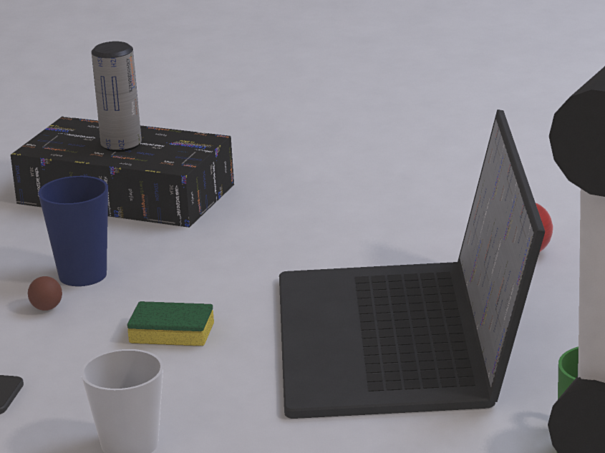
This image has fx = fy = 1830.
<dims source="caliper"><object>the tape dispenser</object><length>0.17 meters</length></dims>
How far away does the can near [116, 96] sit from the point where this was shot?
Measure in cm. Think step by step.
Physical span ≈ 14.1 cm
Endpoints: (111, 41), (122, 151)
Span in the image = √((122 − 111)² + (151 − 41)²) = 111 px
Distance = focal length × physical span / span in the image = 1830 × 14.1 / 111 = 232.5 cm
